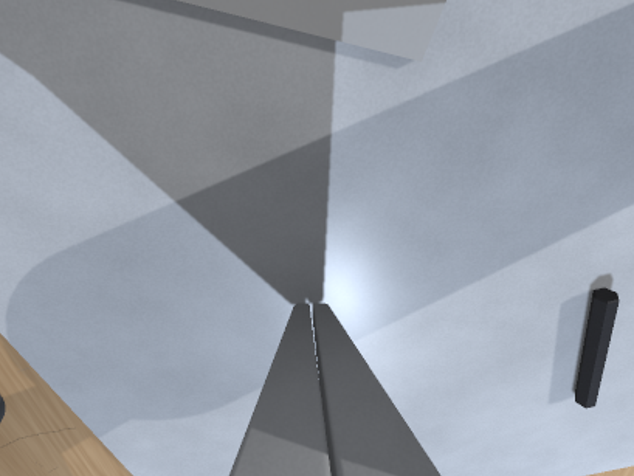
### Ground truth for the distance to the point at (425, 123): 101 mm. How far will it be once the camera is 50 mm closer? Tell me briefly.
Going by the figure you gave, it's 51 mm.

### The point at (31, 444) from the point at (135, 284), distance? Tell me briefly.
96 mm

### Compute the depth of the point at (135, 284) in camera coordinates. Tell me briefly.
Depth: 117 mm.

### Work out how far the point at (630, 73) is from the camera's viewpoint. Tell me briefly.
The camera is 102 mm from the point at (630, 73).

